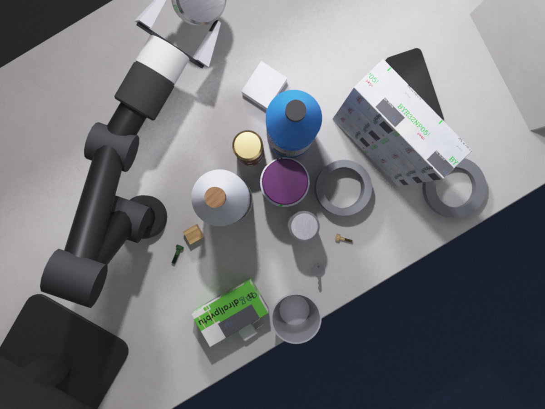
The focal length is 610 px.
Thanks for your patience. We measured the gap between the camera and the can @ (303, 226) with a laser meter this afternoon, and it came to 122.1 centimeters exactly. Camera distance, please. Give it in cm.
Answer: 122.1
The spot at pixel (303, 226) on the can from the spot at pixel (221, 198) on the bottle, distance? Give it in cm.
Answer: 25.8
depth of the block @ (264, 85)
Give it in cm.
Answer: 133.7
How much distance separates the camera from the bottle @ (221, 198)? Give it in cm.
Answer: 101.5
